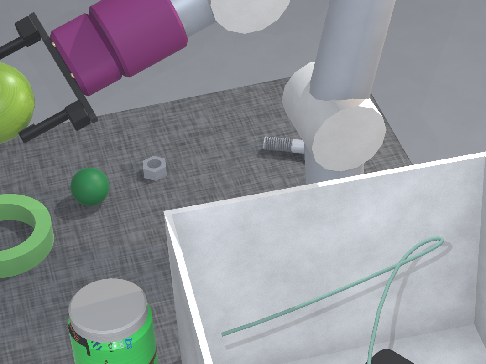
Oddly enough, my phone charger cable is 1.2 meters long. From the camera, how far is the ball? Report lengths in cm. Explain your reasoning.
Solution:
True size ~ 4.2 cm
Edges: (70, 187), (109, 187)
Apparent size = 109 - 70 = 39 px
Focal length ~ 1450 px
Distance = focal length * true size / apparent size = 1450 * 4.2 / 39 = 156.2 cm
